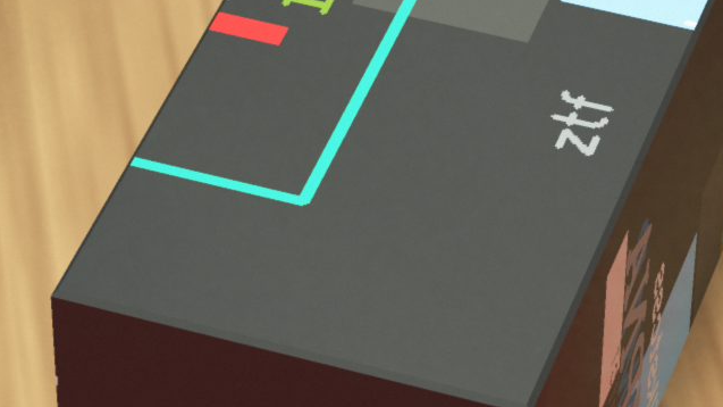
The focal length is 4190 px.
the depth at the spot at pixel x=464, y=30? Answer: The camera is 56.9 cm from the spot at pixel x=464, y=30.
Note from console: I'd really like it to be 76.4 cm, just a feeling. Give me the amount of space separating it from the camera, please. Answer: I'd say 56.9 cm.
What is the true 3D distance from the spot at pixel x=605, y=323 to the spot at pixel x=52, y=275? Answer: 11 cm
